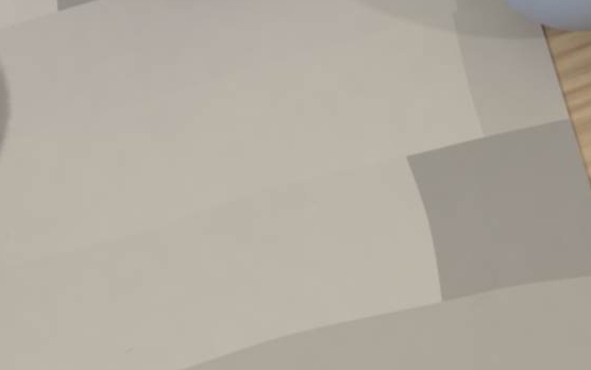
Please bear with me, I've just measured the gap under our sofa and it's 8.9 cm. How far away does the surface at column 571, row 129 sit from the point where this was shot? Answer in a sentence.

I'd estimate 40.7 cm.

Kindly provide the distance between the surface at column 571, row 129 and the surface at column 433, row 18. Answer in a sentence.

It comes to 6 cm.

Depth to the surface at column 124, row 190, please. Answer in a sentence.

It's 43.6 cm away.

